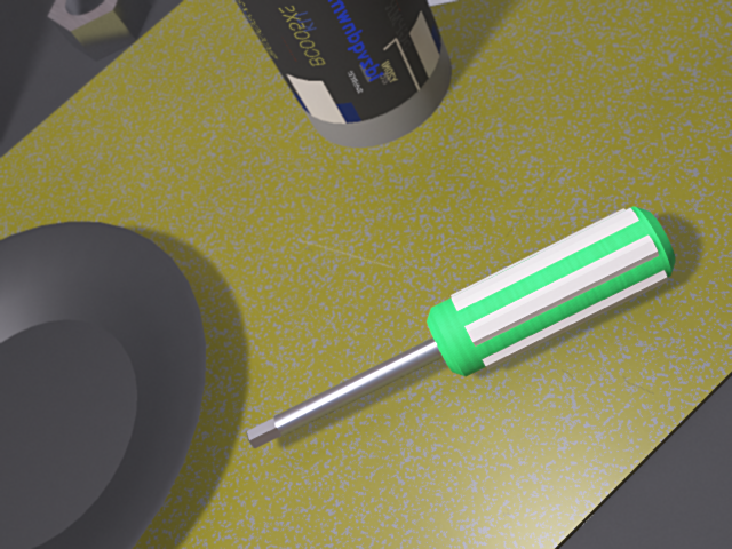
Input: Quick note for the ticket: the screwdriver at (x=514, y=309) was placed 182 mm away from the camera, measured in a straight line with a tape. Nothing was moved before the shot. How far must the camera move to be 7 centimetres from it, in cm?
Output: 11.2 centimetres
